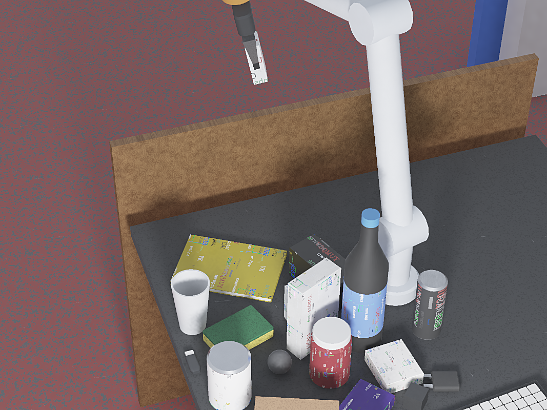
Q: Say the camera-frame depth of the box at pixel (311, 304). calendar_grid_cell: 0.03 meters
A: Approx. 2.01 meters
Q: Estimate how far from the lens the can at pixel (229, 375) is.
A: Approx. 1.92 meters
